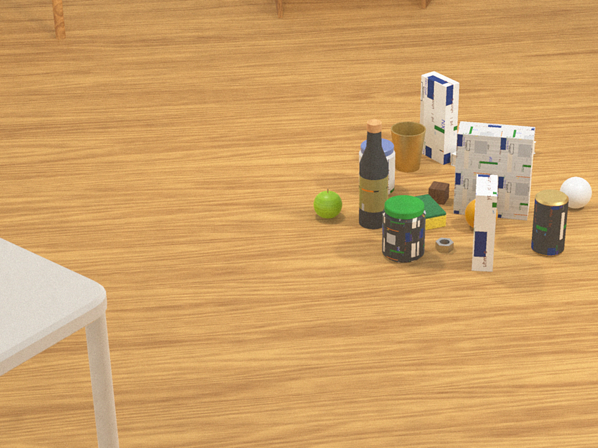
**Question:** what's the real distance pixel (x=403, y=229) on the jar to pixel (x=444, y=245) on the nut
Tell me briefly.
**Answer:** From pixel (x=403, y=229) on the jar to pixel (x=444, y=245) on the nut it is 11 cm.

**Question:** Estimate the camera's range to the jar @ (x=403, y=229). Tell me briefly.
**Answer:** Seen from the camera, the jar @ (x=403, y=229) lies at a depth of 261 cm.

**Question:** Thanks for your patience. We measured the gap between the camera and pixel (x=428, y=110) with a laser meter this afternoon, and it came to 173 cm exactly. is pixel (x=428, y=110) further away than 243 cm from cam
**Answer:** no

